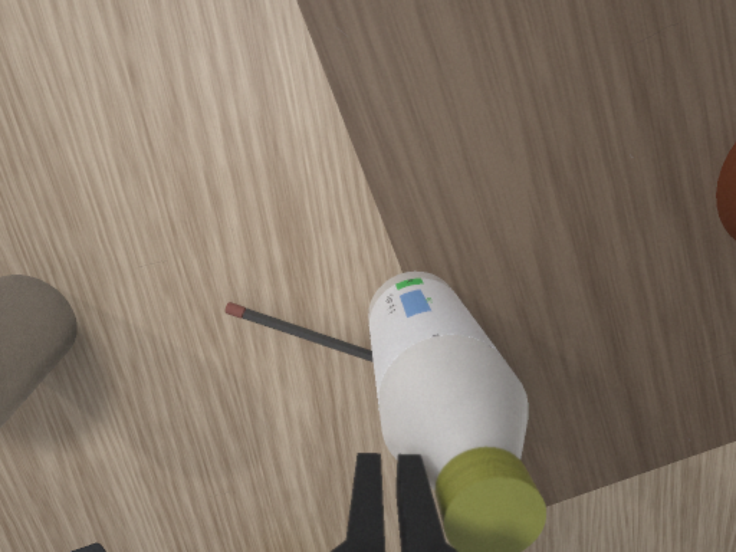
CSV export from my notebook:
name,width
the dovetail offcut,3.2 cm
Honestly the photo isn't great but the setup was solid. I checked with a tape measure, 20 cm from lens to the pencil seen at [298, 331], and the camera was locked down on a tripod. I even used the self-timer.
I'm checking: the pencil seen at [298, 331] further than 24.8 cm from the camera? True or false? False
